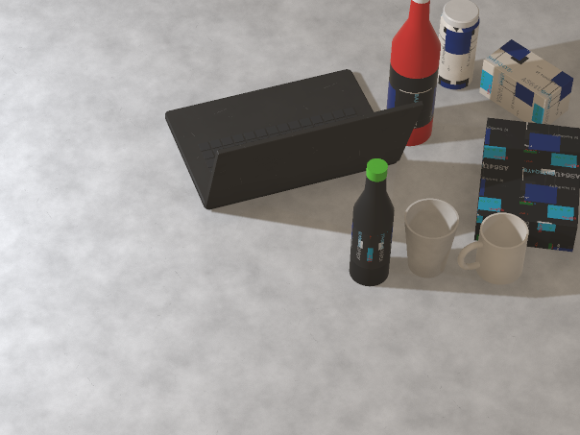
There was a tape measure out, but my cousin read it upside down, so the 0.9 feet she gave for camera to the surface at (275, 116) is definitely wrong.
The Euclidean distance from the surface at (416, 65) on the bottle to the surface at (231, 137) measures 1.1 feet.
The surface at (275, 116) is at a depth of 10.2 feet.
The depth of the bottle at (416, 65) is 9.7 feet.
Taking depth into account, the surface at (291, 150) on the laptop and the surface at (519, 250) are 1.2 feet apart.
